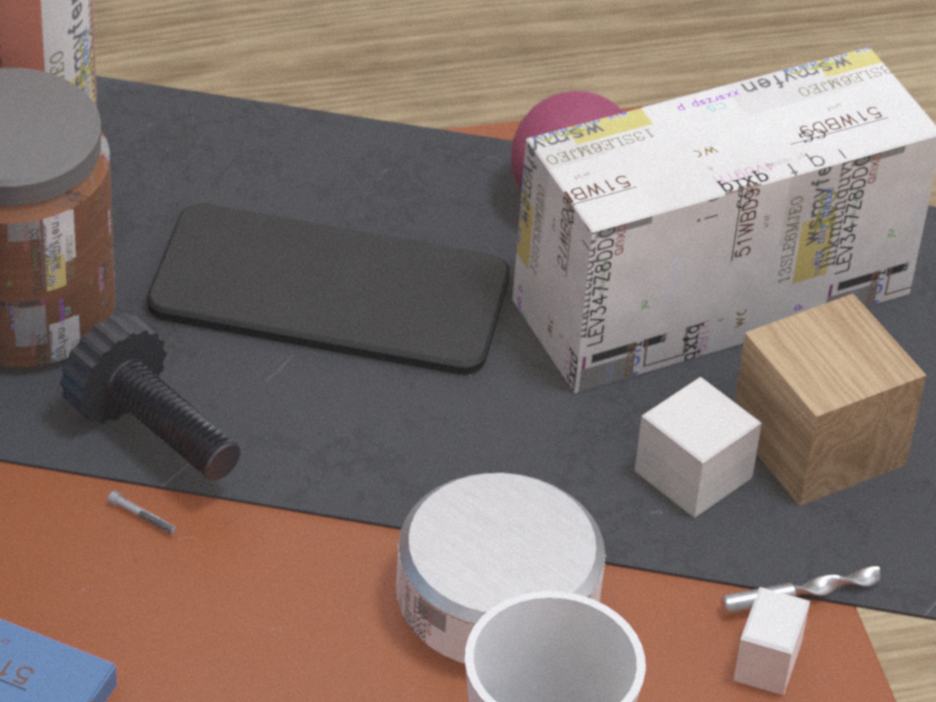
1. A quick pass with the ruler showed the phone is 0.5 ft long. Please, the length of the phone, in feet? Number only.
0.5
